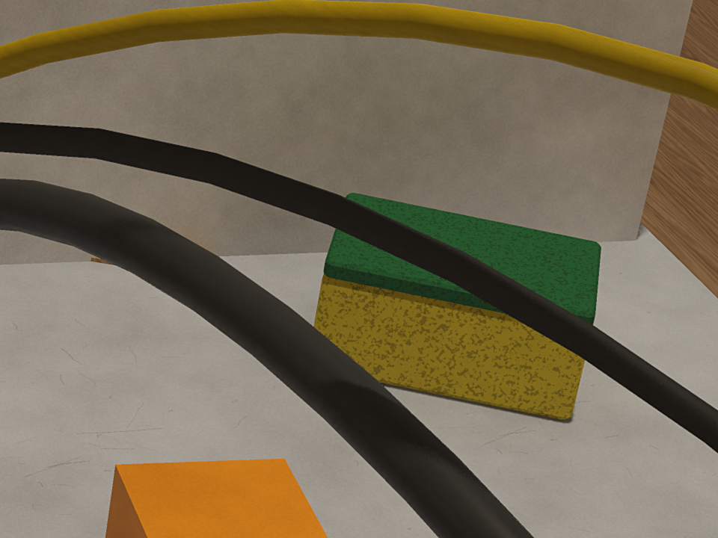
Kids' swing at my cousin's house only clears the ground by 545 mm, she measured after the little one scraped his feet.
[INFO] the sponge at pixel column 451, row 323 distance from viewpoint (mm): 803
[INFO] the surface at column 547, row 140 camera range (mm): 912
